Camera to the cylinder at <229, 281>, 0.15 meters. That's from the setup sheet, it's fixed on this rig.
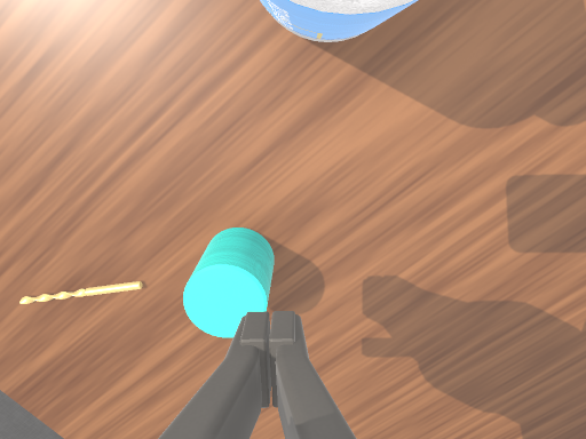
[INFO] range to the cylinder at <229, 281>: 0.15 meters
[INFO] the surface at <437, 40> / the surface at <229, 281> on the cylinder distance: 0.12 meters
